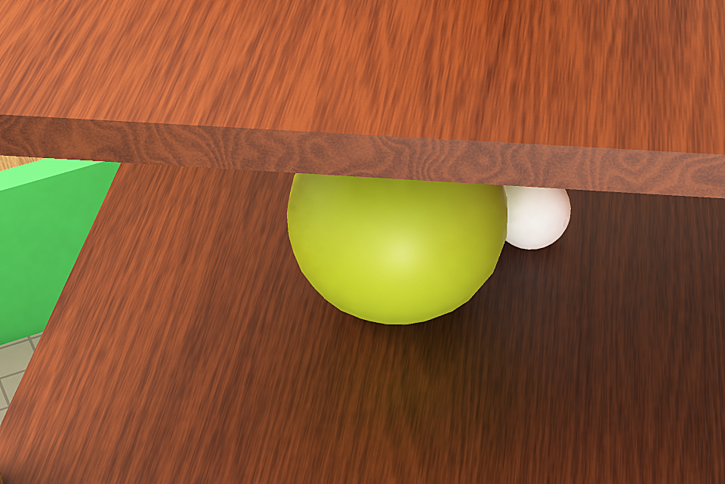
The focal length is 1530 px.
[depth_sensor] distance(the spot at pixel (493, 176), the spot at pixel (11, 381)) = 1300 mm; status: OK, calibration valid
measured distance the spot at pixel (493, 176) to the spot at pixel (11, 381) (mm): 1300
